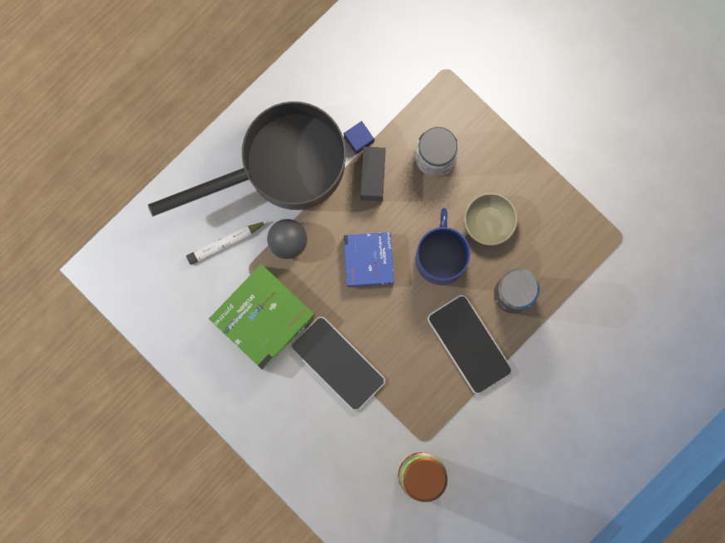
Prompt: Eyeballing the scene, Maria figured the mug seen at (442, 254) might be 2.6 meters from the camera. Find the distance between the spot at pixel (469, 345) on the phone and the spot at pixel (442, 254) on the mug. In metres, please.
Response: 0.16

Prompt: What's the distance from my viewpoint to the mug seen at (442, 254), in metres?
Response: 3.08

